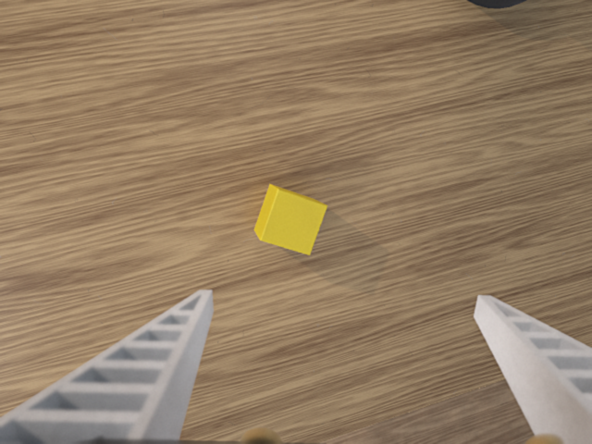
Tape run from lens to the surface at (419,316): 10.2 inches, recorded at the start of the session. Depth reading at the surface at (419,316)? You said it's 10.2 inches.
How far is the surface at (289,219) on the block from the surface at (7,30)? Straight line: 6 inches.
